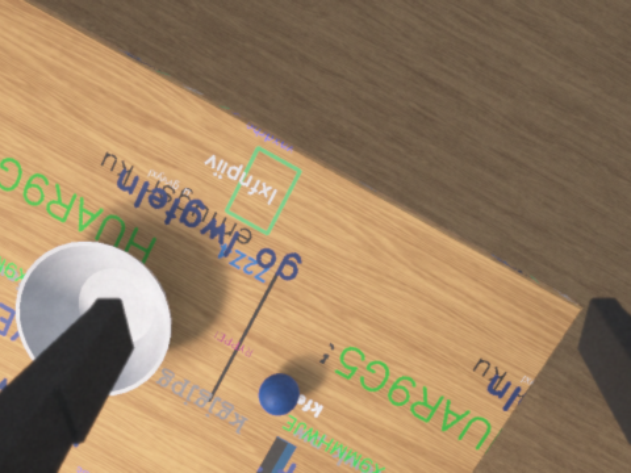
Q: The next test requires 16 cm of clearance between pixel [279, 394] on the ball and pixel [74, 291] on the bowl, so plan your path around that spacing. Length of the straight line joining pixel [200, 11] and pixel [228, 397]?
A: around 114.5 cm
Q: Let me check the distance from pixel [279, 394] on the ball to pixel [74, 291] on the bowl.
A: around 19.1 cm
